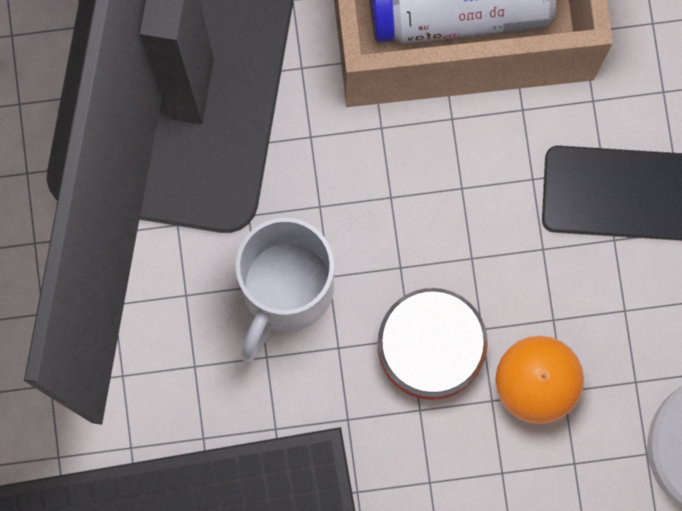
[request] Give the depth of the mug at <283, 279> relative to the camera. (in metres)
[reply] 1.68
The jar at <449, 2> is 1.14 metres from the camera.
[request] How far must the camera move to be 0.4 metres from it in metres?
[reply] 0.74
